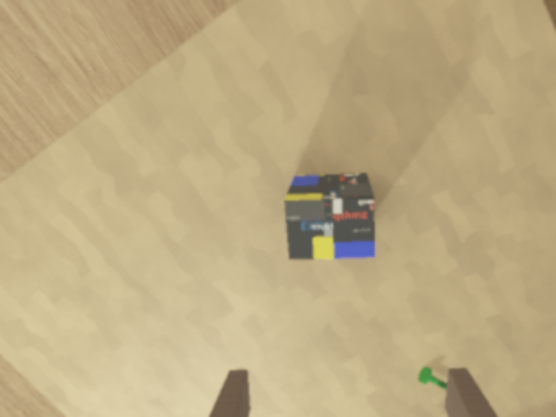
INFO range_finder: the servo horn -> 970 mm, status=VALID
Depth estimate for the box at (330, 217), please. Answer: Approximately 334 mm.
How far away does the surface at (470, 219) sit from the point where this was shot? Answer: About 406 mm.
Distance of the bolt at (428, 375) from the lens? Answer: The bolt at (428, 375) sits about 445 mm away.
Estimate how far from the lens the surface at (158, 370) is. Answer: Somewhere near 507 mm.
